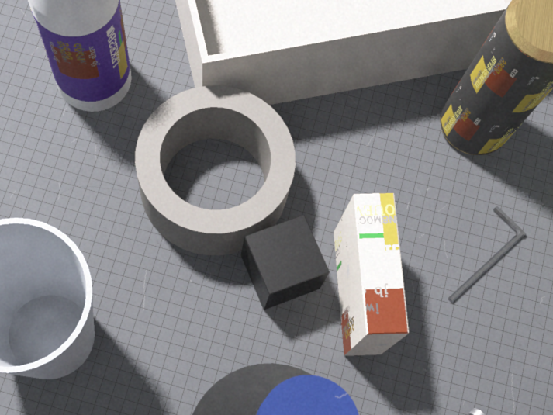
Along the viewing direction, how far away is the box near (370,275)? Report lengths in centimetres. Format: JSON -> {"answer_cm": 47.1}
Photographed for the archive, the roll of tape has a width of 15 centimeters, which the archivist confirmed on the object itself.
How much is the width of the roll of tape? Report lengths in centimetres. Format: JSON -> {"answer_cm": 15}
